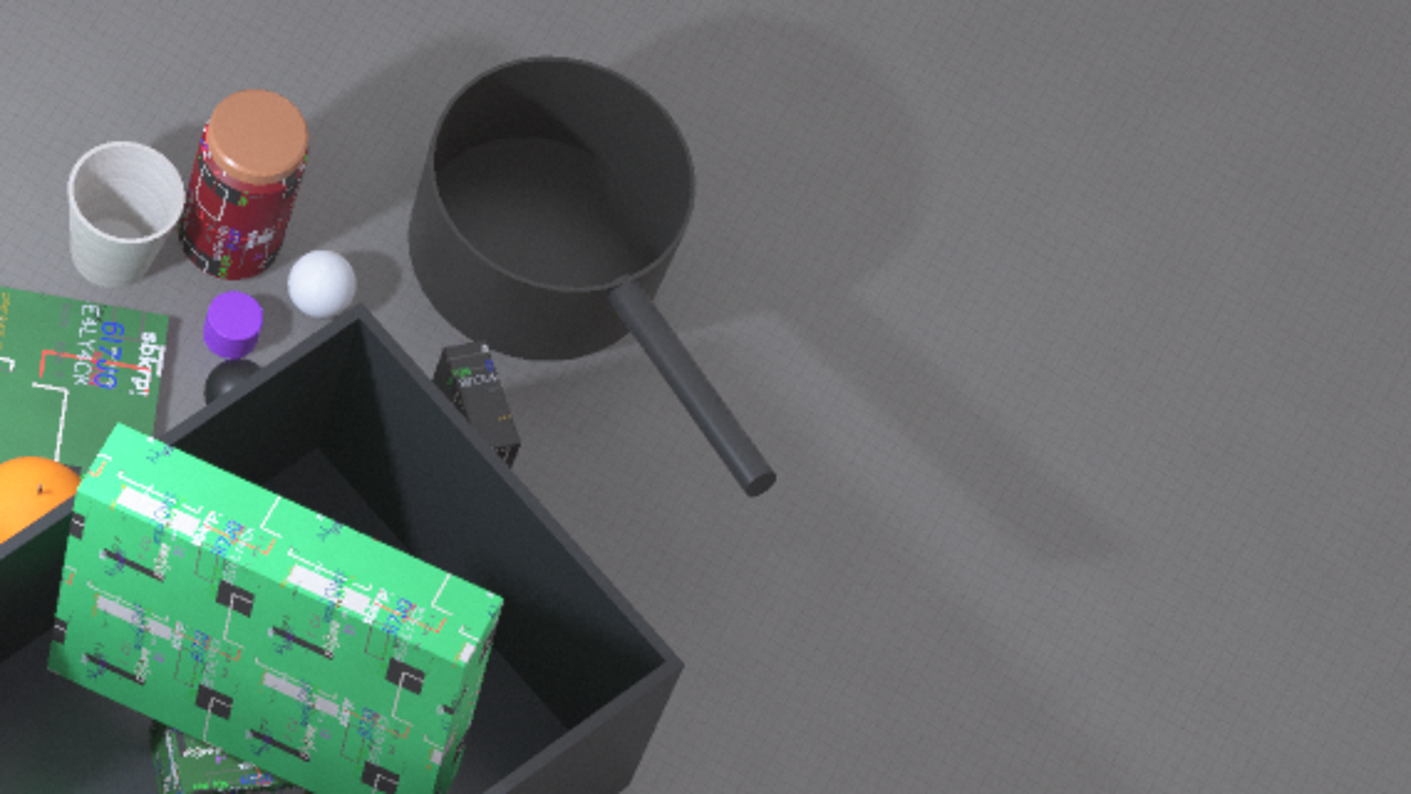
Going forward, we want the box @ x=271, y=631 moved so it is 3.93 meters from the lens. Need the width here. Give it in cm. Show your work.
Distance from the camera: about 385.6 cm
Opposite edges: (71, 541), (470, 723)
Apparent span = sqrt((470 - 71)^2 + (723 - 541)^2) = 439 px
Focal length: about 6620 px
Real span = distance from the camera * apparent span / focal length = 385.6 * 439 / 6620 = 25.6 cm
